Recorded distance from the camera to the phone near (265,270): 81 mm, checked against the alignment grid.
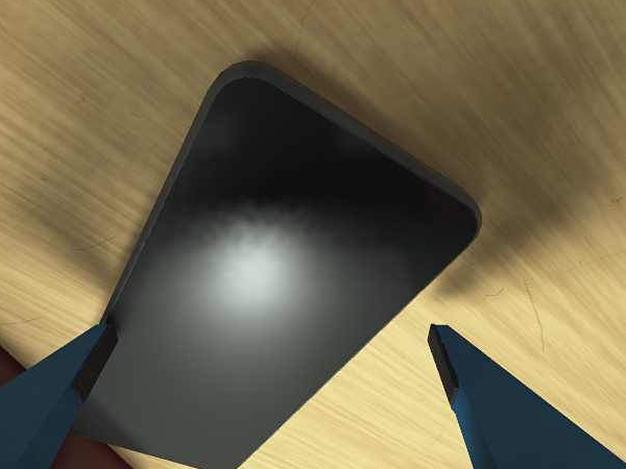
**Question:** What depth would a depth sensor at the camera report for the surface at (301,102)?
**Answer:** 62 mm

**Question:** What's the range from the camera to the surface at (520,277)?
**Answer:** 91 mm

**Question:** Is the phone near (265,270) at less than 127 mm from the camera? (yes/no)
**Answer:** yes

